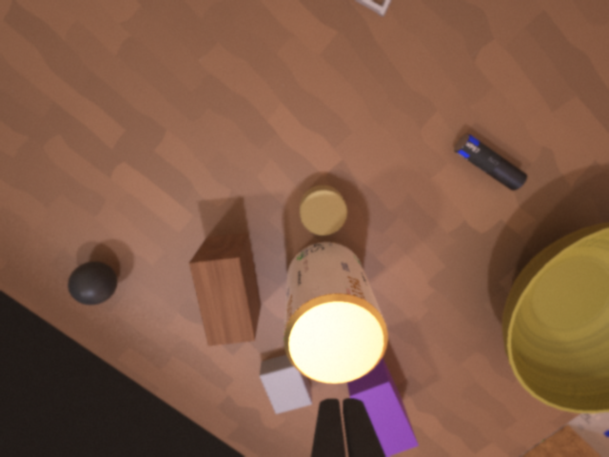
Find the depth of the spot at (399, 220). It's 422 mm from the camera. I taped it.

422 mm

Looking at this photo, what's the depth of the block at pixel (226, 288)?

363 mm

